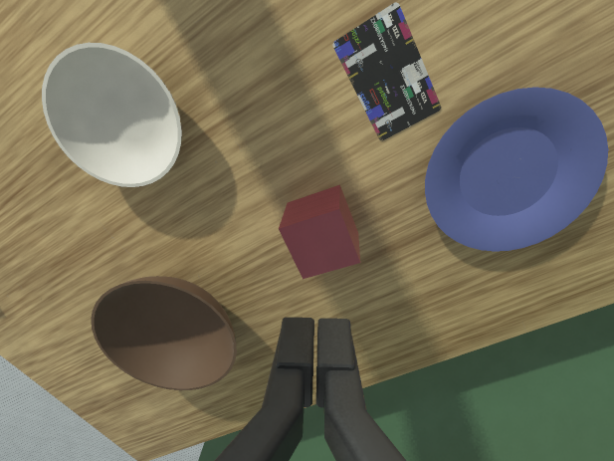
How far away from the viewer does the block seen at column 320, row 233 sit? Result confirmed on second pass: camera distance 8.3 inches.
8.3 inches
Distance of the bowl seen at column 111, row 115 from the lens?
approx. 8.8 inches
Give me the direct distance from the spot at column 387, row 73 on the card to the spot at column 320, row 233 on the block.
approx. 3.8 inches
